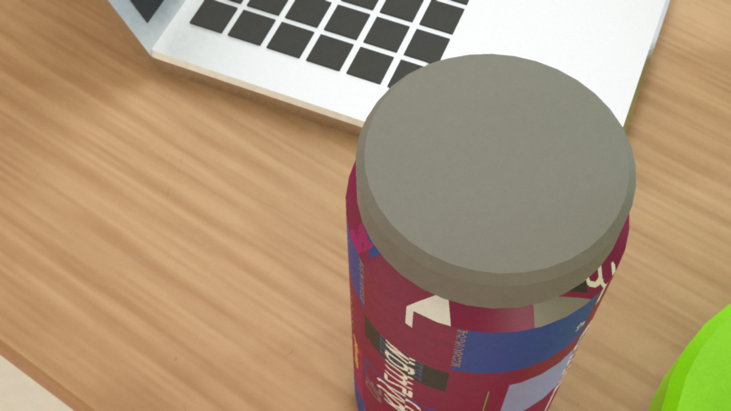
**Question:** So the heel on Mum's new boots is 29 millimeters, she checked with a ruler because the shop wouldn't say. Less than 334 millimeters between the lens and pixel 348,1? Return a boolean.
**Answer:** false

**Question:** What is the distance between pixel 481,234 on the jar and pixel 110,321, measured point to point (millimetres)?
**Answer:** 200

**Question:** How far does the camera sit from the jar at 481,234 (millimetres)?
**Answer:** 199

